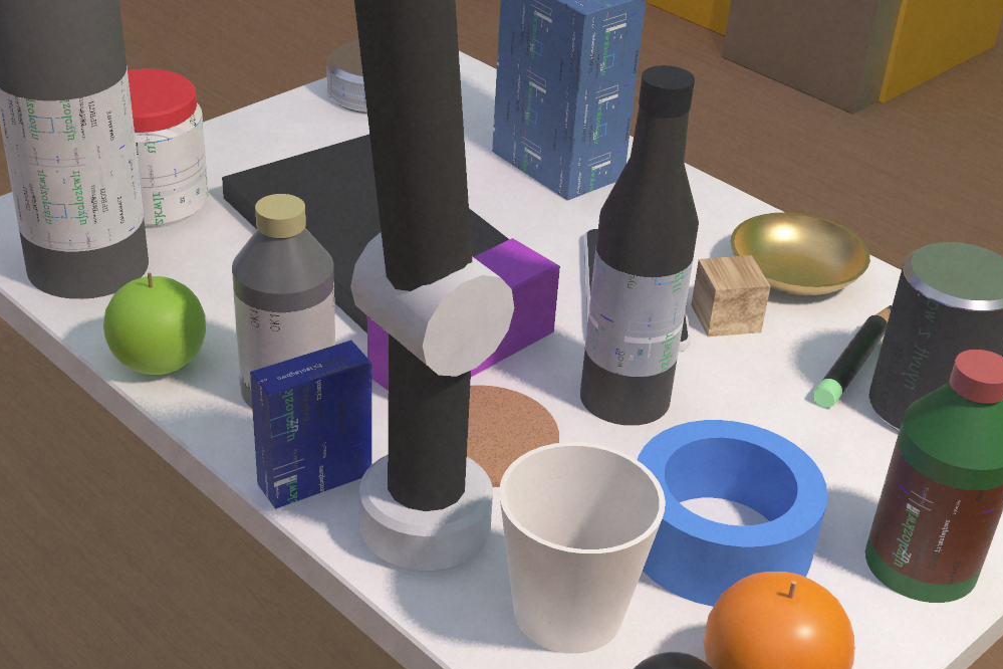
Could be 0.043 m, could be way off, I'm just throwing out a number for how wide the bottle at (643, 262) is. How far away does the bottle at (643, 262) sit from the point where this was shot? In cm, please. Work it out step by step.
Actual size ≈ 5.8 cm
Opposite edges: (597, 239), (694, 250)
Size in the image = √((694 - 597)² + (250 - 239)²) = 98 px
Focal length ≈ 1470 px
Distance from the camera = focal length · actual size / size in the image = 1470 · 5.8 / 98 = 87.0 cm
